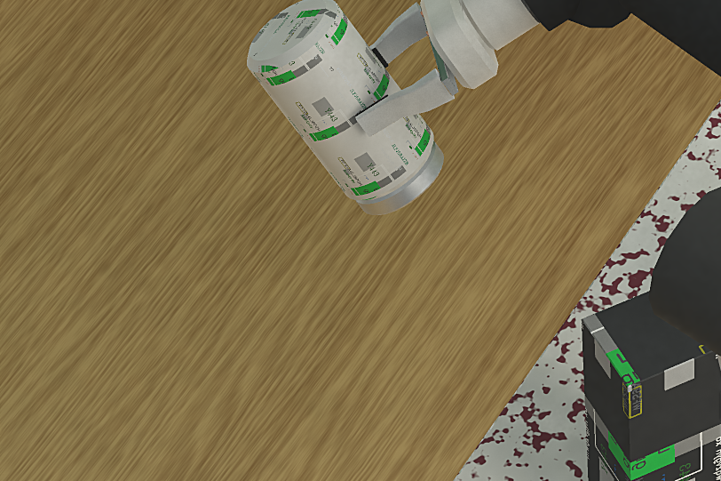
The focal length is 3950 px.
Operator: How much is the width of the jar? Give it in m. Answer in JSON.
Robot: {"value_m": 0.08}
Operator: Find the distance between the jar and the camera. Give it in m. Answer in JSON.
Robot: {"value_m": 2.76}
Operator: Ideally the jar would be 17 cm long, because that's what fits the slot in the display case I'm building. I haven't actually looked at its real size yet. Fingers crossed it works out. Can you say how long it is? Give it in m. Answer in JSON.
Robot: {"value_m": 0.16}
